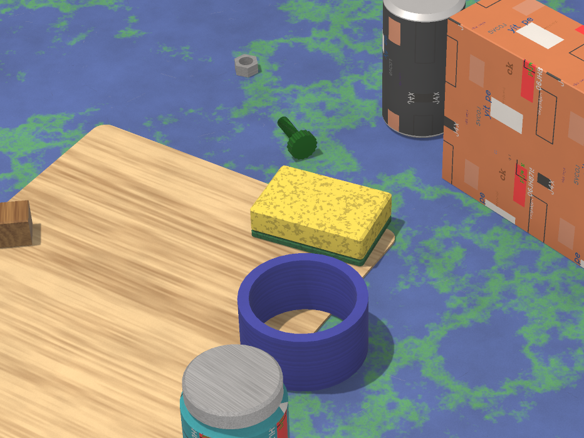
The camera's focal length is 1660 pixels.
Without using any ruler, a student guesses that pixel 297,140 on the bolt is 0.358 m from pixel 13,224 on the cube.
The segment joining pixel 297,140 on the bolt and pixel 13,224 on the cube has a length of 0.24 m.
